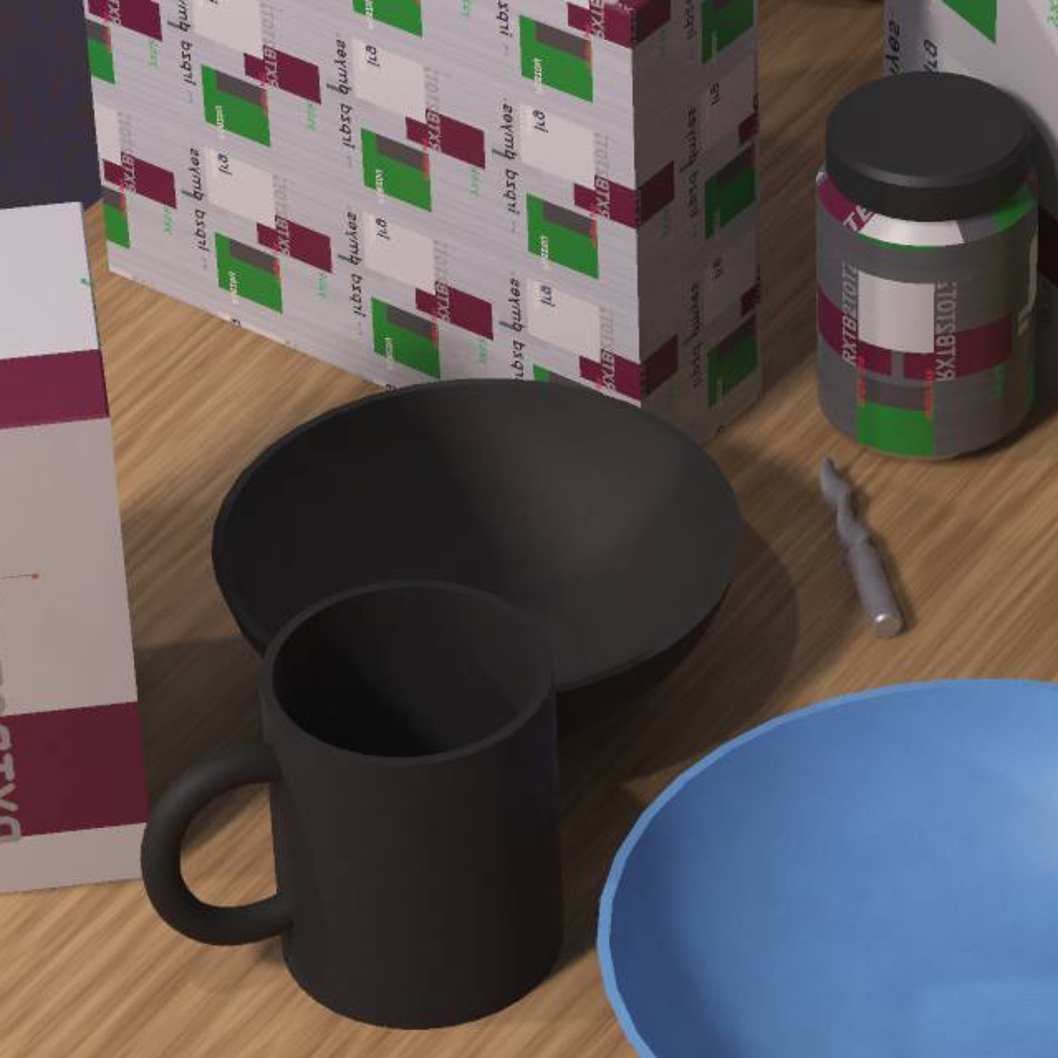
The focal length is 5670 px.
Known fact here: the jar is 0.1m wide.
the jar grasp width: 0.1m.
